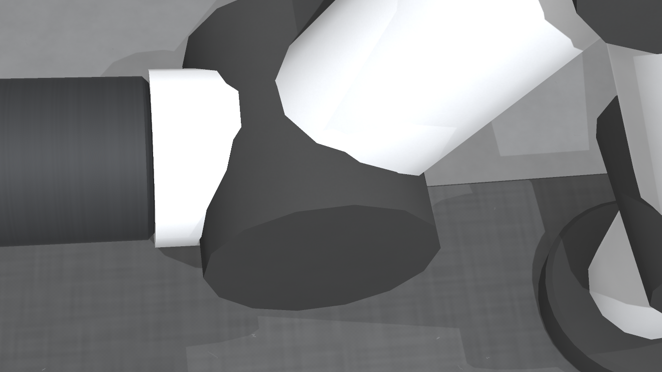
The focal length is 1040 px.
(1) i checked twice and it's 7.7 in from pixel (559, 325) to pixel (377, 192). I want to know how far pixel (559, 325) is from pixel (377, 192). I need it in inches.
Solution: 7.7 in
